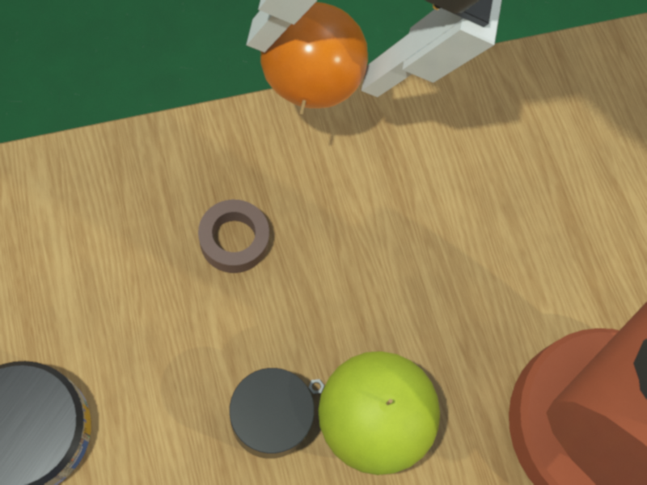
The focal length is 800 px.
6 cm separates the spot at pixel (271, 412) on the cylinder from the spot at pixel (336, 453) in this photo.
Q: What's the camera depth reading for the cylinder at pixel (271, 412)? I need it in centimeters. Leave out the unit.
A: 62.9
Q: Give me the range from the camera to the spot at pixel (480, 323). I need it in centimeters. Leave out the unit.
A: 71.8
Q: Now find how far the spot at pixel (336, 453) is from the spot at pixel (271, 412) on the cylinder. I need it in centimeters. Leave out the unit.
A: 6
